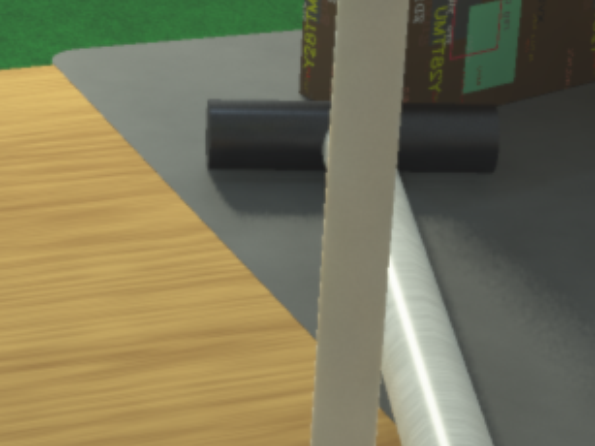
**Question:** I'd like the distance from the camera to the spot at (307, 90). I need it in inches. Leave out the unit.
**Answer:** 37.7

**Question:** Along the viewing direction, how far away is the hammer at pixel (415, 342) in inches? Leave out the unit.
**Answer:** 27.1

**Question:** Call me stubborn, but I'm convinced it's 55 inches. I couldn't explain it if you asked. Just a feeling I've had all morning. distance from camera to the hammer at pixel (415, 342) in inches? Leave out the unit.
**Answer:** 27.1

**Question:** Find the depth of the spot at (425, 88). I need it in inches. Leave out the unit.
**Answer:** 36.6

